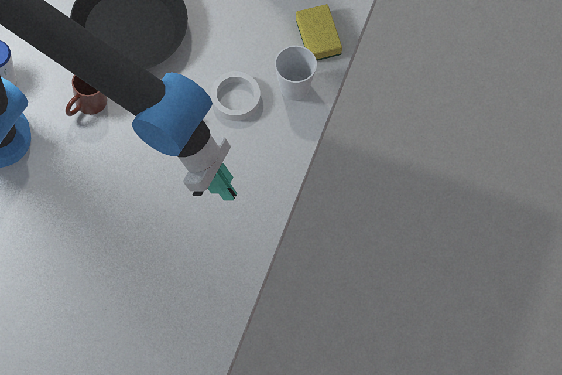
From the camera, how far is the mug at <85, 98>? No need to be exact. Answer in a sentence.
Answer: The camera is separated from the mug at <85, 98> by 4.2 m.
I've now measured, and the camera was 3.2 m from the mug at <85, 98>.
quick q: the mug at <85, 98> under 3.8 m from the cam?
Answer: yes
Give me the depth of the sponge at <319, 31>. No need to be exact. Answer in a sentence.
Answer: The sponge at <319, 31> has a depth from the camera of 3.3 m.
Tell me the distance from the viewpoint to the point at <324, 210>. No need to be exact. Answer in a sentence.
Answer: The range from the camera to the point at <324, 210> is 3.9 m.
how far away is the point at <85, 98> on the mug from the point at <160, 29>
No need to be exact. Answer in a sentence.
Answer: Going straight from the point at <85, 98> on the mug to the point at <160, 29> covers 0.2 m.
